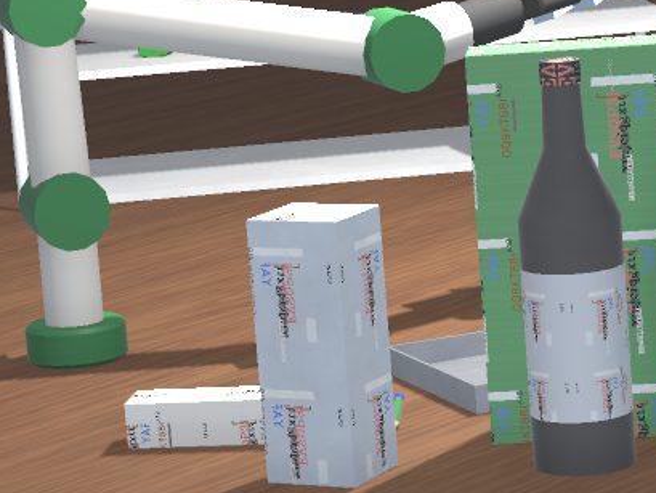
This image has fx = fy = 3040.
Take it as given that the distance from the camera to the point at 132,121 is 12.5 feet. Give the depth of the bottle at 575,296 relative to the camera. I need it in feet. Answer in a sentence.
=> Measured from the camera, the bottle at 575,296 is 6.3 feet away.
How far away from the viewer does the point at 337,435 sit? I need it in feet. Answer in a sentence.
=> The point at 337,435 has a depth from the camera of 6.4 feet.
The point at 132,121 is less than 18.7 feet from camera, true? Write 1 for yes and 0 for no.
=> 1
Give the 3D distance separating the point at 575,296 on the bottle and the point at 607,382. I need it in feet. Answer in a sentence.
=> The Euclidean distance from the point at 575,296 on the bottle to the point at 607,382 measures 0.2 feet.
